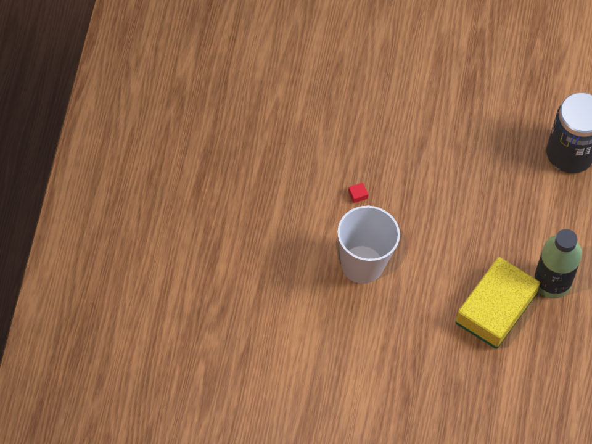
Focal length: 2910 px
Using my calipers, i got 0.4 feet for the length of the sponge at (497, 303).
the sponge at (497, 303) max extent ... 0.4 feet.
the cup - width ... 0.3 feet.
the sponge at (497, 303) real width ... 0.3 feet.
